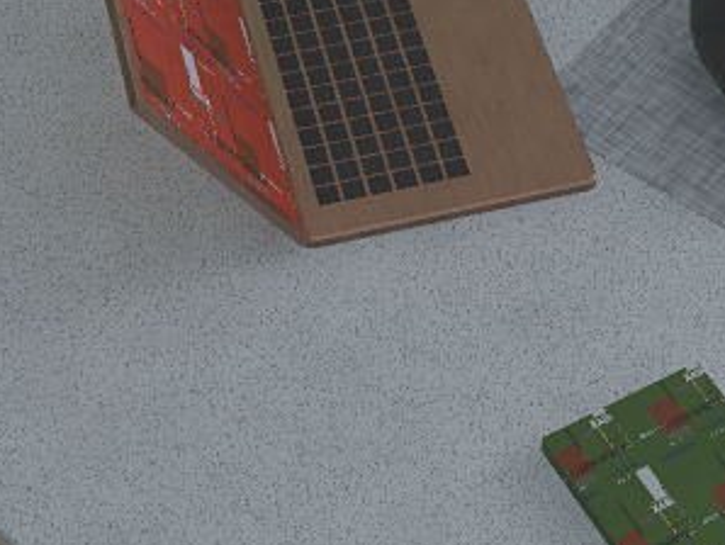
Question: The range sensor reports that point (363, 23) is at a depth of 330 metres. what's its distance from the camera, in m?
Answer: That 330 metres doesn't fit this picture. I'd estimate 1.56 metres.

